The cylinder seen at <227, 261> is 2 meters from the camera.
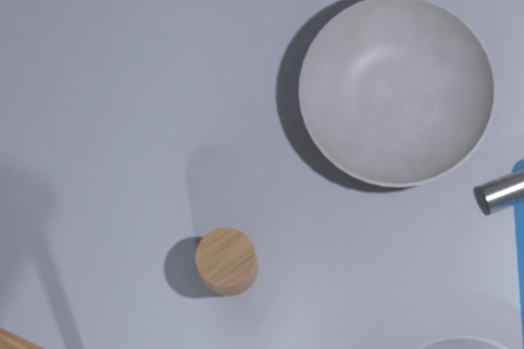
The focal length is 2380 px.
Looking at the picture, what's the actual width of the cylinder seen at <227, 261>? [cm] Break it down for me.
Depth = 200.0 cm (from the question)
Edge pixels: (199, 271), (254, 252)
Size in the image = √((254 − 199)² + (271 − 252)²) = 58 px
Actual size = depth × size in the image ÷ focal length = 200.0 × 58 ÷ 2380 = 4.9 cm
